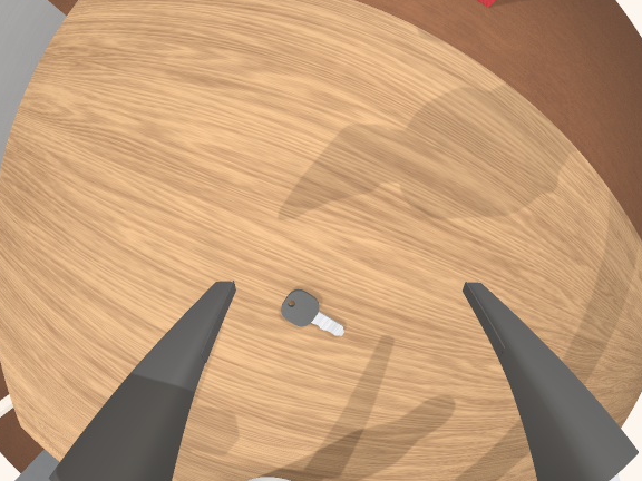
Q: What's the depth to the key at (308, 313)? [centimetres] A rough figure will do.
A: approximately 14cm
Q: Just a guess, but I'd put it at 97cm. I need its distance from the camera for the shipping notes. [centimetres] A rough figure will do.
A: approximately 14cm
